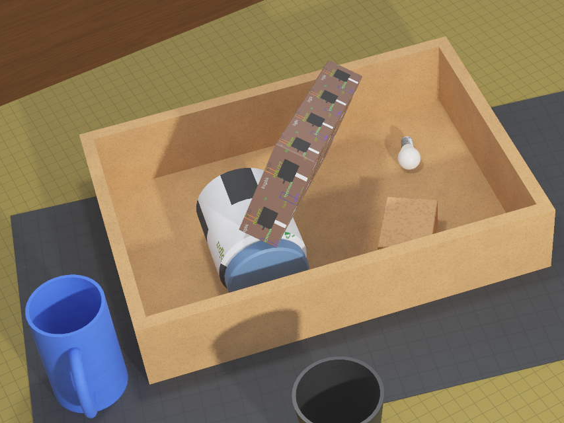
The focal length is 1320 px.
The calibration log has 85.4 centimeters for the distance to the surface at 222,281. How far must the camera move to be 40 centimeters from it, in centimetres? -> That would be 45.4 centimeters.
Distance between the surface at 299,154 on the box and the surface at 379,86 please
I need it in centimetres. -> It comes to 19.7 centimeters.
